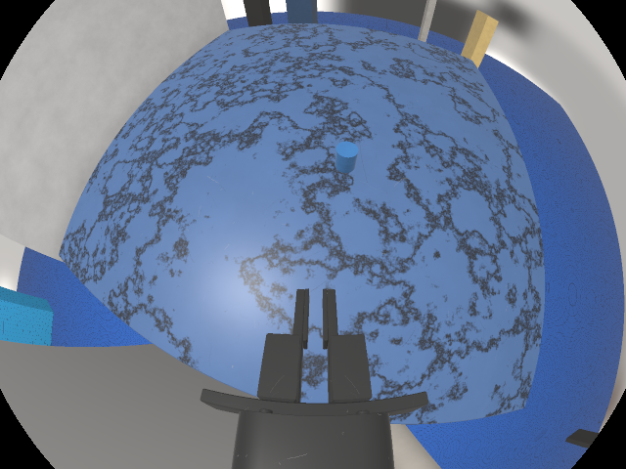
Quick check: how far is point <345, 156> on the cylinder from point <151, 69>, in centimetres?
About 58.4 centimetres
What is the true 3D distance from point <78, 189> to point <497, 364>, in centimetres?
About 77.5 centimetres
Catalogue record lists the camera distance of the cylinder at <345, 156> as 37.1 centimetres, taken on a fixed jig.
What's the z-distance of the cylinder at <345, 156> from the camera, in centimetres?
37.1 centimetres
